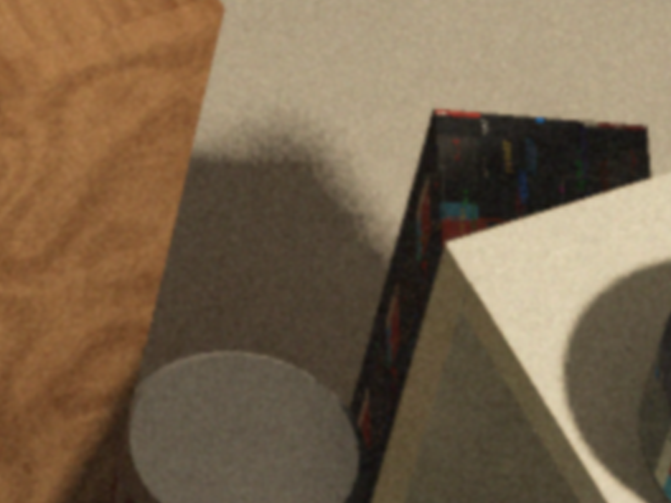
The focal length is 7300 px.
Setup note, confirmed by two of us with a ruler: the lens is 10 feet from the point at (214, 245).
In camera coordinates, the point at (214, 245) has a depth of 10 feet.
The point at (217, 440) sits 9 feet from the camera.
